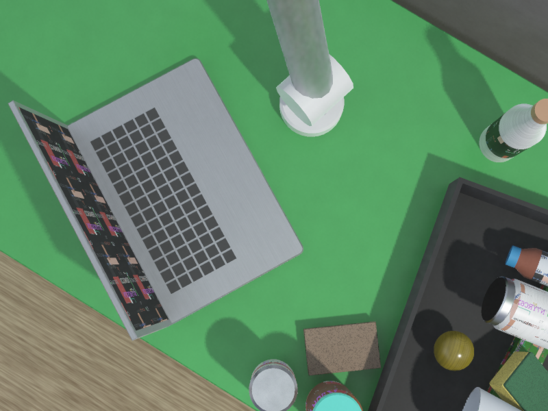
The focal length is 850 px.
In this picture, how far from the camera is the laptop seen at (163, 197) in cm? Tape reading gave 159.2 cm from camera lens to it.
159.2 cm
